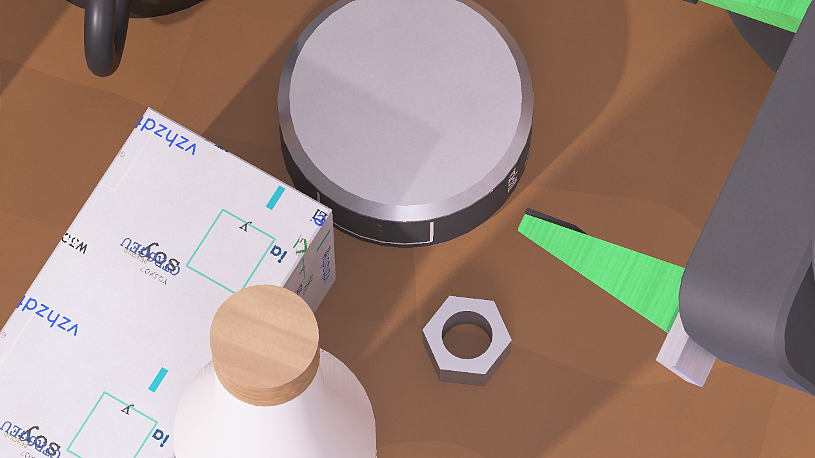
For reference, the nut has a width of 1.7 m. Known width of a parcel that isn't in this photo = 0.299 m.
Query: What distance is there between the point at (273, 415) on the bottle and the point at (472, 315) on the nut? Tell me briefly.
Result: Just about 0.225 m.
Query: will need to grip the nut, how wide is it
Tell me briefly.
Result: 1.7 m can't be right. It looks like about 0.029 m.
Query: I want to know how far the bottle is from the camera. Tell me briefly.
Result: The camera is 1.164 m from the bottle.
